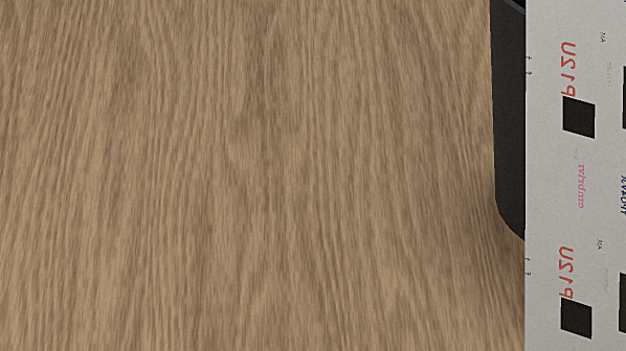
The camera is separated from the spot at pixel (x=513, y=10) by 107.8 centimeters.
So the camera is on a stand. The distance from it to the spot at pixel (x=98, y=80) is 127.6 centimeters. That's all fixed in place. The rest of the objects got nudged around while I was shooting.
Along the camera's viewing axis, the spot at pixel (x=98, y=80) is 127.6 centimeters out.
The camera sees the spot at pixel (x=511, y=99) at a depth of 109.7 centimeters.
